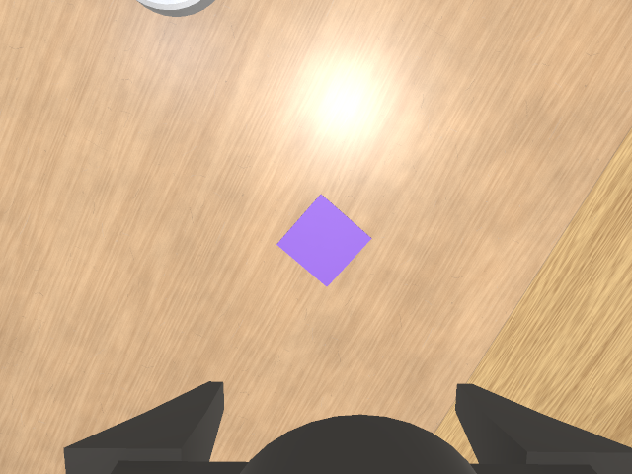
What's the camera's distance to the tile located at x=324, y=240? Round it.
approximately 15in

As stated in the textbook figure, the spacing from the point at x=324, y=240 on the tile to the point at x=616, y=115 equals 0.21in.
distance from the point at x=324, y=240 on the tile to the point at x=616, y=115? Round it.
That 0.21in doesn't fit this picture. I'd estimate 10in.

